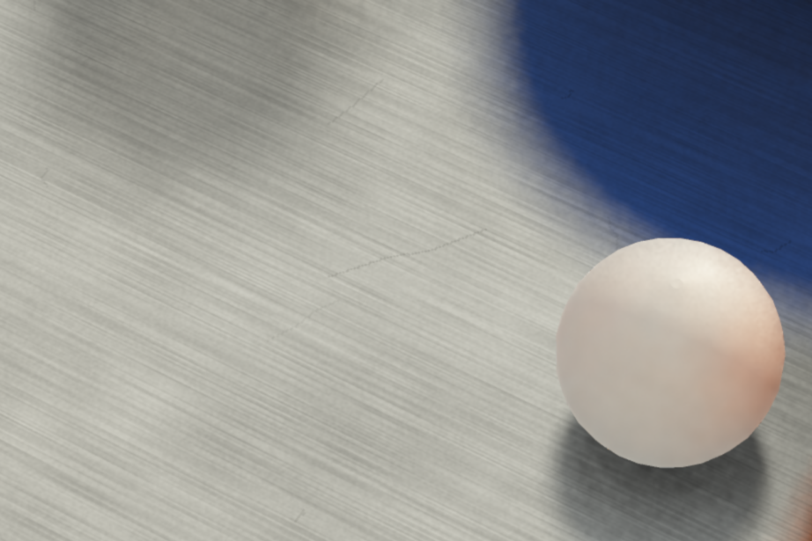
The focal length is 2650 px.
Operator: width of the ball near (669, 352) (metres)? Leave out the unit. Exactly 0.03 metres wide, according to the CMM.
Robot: 0.03
